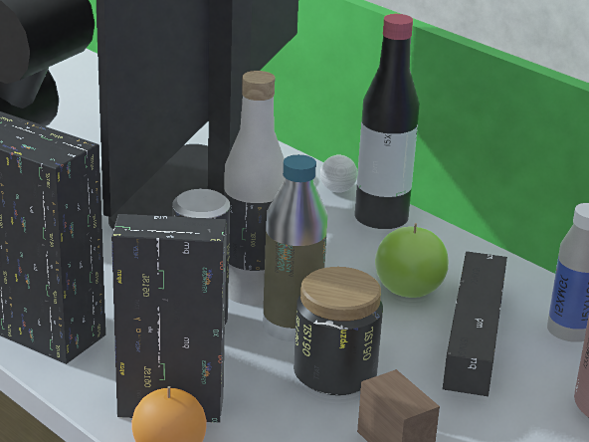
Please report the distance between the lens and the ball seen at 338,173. around 152.6 centimeters
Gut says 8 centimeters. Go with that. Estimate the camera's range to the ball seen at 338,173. around 152.6 centimeters
